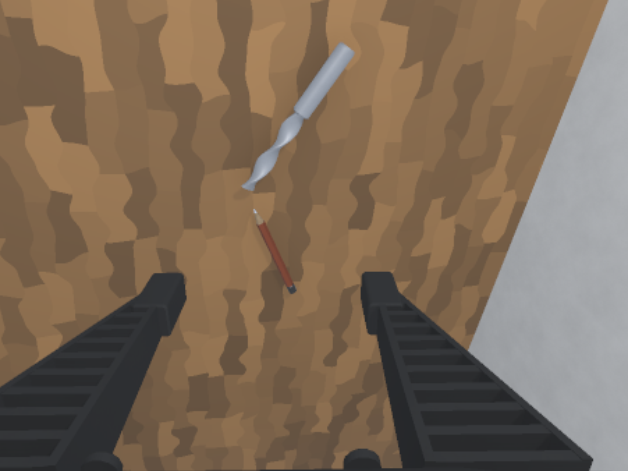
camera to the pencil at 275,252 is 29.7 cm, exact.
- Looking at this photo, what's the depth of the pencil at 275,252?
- 29.7 cm
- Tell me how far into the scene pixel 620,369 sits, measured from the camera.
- roughly 52.6 cm
